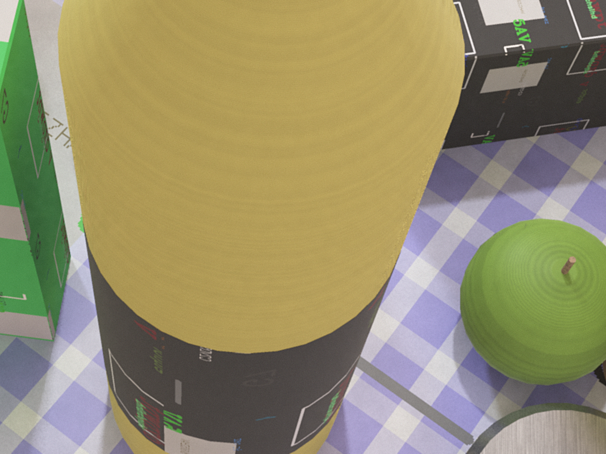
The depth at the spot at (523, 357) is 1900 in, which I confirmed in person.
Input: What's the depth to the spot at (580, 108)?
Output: About 21 in
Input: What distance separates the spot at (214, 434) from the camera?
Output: About 15 in
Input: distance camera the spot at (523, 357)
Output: About 18 in, going by the photo. Is 1900 in a typo?
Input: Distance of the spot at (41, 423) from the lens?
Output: About 18 in
